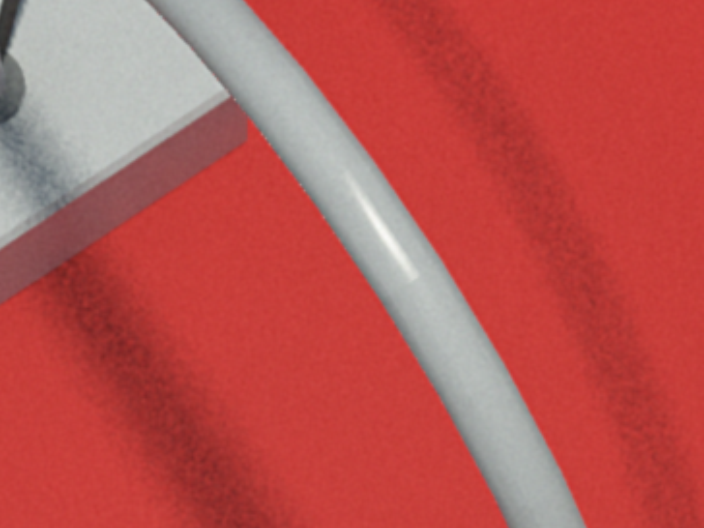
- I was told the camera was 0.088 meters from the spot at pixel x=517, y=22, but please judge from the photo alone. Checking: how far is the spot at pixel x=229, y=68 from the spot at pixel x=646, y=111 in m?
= 0.391
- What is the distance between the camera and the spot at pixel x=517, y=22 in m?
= 0.803
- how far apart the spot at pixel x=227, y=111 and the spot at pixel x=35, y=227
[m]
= 0.056
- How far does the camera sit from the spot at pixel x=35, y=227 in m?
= 0.724
